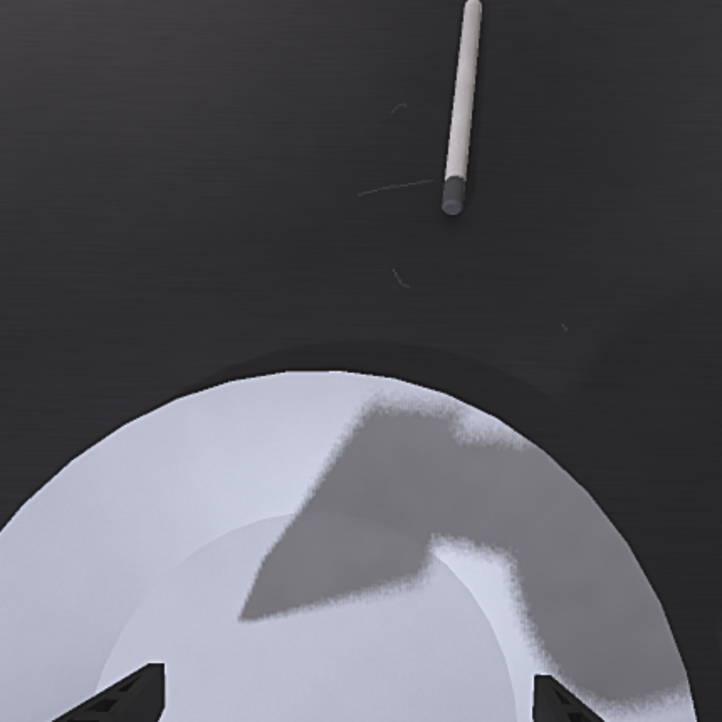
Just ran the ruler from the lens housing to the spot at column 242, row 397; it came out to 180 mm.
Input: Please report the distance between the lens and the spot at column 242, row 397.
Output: 180 mm
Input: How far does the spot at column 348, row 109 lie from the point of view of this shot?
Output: 252 mm
